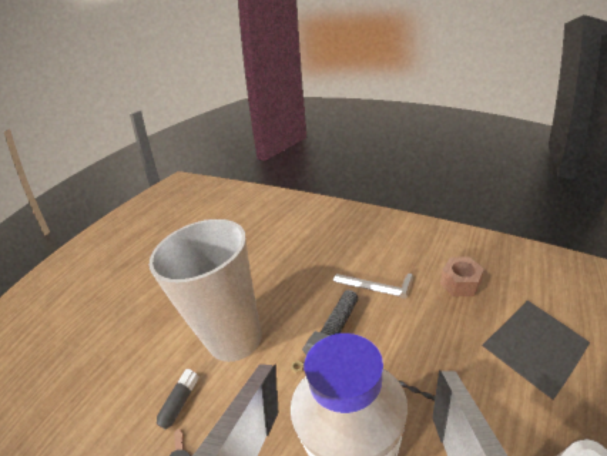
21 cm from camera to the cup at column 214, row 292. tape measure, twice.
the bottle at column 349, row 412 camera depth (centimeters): 10.7
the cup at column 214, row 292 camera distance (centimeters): 21
